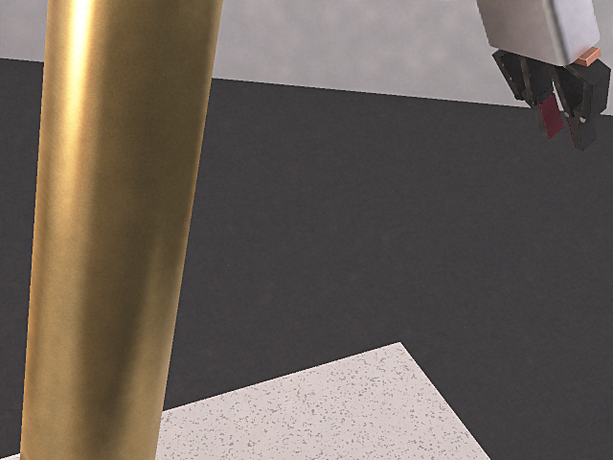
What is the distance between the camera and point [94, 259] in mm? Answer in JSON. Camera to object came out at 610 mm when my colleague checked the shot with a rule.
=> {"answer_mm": 610}
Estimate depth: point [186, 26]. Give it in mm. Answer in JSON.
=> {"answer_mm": 552}
